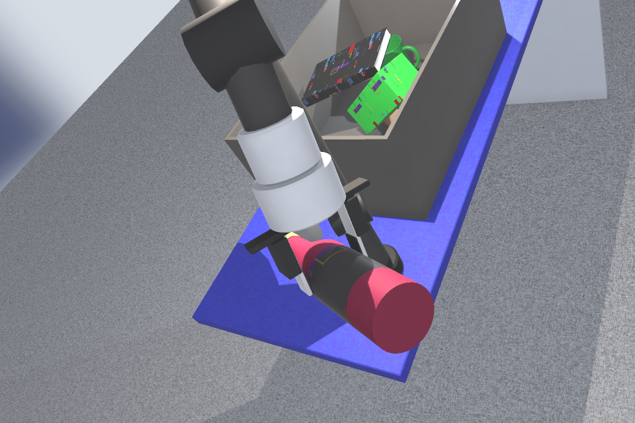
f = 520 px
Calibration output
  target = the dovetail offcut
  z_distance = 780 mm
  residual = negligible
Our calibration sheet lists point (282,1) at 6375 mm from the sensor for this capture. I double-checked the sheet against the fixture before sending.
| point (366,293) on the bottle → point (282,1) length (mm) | 6419 |
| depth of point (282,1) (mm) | 6375 |
